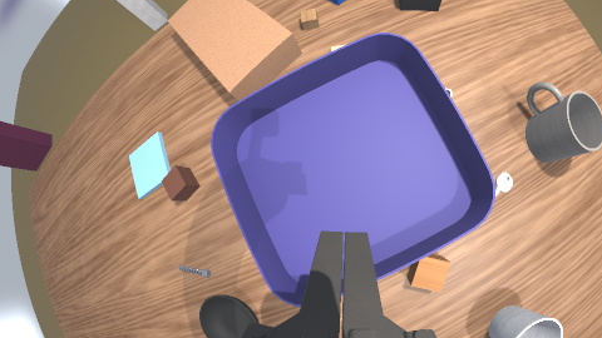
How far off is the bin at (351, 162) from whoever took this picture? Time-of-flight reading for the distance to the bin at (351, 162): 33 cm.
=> That's given as 33 cm.
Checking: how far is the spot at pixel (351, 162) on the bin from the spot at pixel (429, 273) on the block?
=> Straight line: 16.6 cm.
